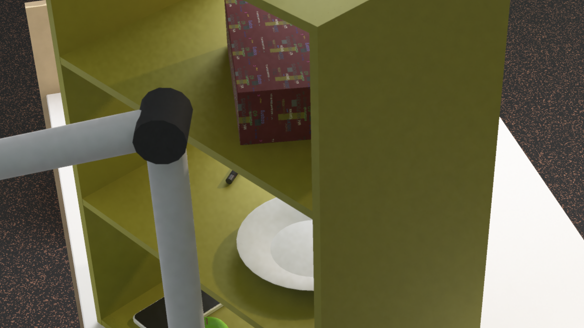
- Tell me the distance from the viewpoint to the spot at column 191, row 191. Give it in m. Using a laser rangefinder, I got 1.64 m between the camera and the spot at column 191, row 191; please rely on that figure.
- The camera is 1.64 m from the spot at column 191, row 191.
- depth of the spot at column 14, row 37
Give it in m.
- 3.99 m.
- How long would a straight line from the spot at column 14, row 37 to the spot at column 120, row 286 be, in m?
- Straight line: 2.39 m.
